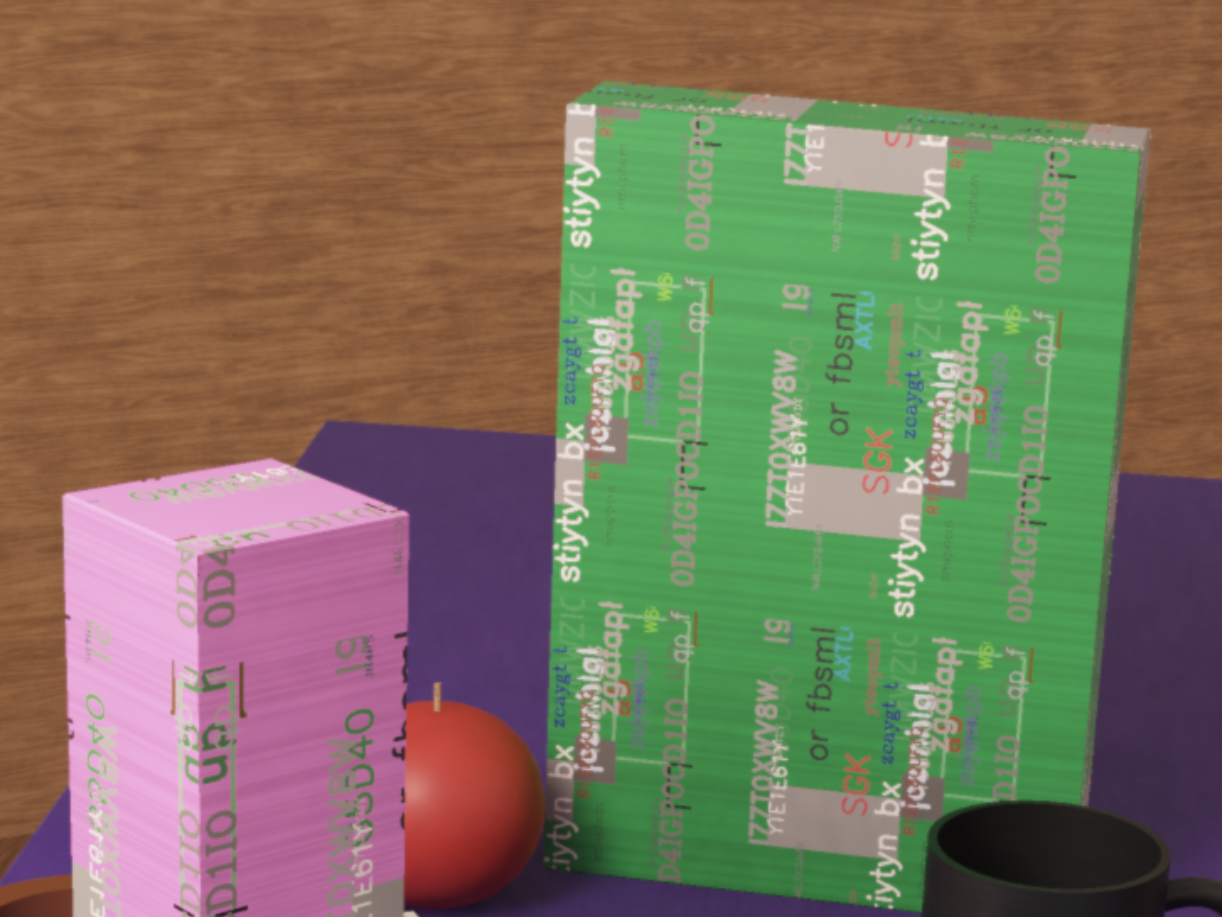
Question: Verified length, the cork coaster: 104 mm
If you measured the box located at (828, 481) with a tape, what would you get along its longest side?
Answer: About 293 mm.

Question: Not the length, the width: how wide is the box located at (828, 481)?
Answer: Around 203 mm, I'd say.

